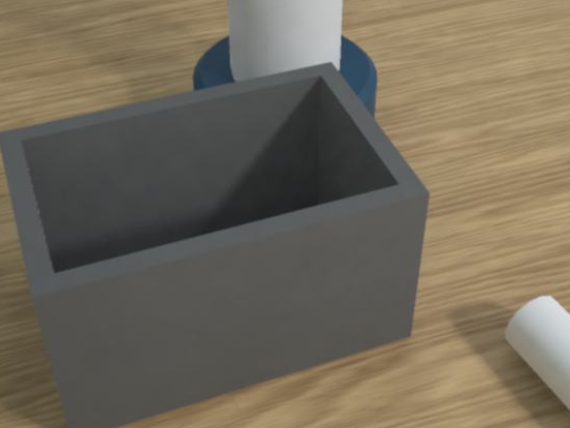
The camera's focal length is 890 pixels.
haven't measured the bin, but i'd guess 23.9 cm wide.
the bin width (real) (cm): 13.8
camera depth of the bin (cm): 30.4
